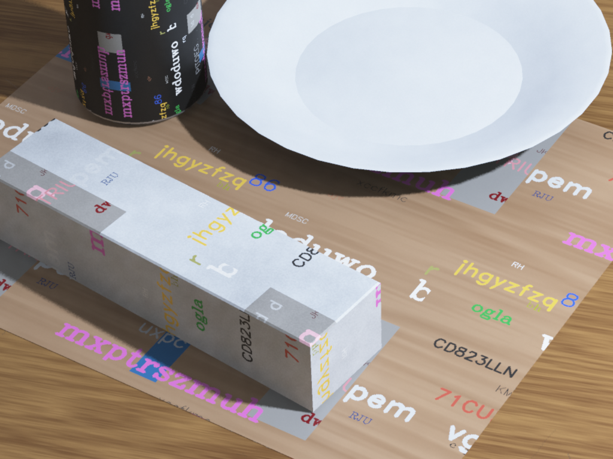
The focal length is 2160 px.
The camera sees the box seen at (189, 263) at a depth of 92 cm.
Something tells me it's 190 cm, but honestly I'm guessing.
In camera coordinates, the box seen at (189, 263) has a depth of 92 cm.
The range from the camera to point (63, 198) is 96 cm.
